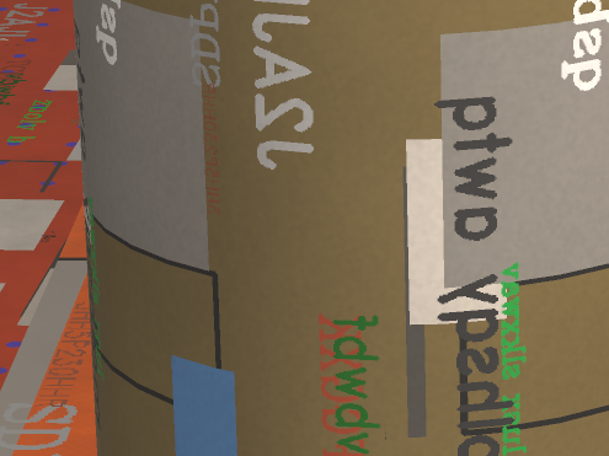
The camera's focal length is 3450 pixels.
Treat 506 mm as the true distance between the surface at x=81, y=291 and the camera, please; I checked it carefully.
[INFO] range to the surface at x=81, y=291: 506 mm
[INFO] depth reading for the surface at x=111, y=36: 329 mm
